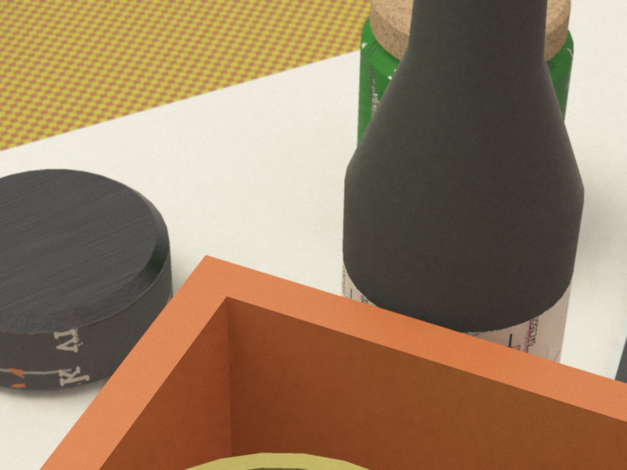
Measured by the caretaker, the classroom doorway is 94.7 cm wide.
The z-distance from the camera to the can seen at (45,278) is 53.5 cm.
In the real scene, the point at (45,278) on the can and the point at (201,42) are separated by 158.7 cm, point to point.
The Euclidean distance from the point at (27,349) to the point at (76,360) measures 1.7 cm.
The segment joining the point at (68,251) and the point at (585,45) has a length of 27.4 cm.
